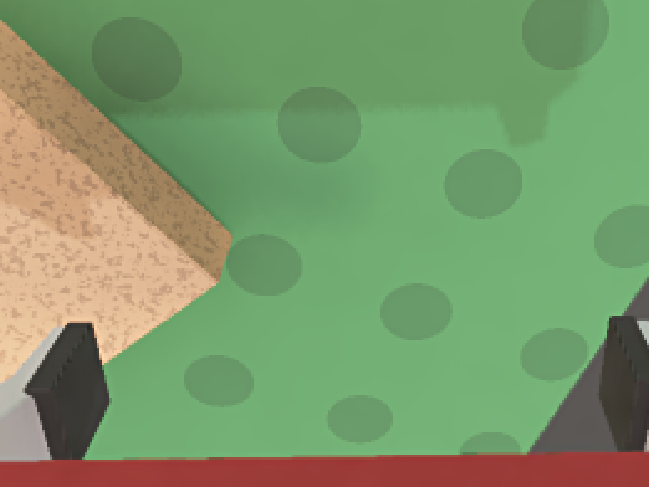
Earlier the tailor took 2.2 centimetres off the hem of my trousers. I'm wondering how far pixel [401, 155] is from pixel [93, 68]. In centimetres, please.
Roughly 8 centimetres

